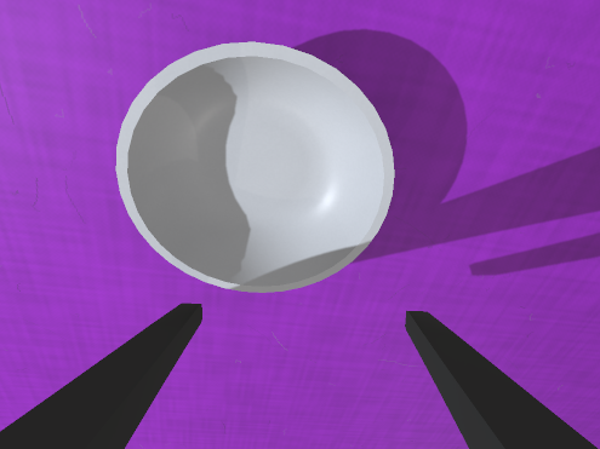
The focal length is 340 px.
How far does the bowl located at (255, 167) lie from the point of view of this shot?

~11.7 cm.

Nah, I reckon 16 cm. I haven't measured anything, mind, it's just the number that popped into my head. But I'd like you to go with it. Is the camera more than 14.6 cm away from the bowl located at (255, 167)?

No.

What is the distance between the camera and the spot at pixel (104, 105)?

~10.8 cm.

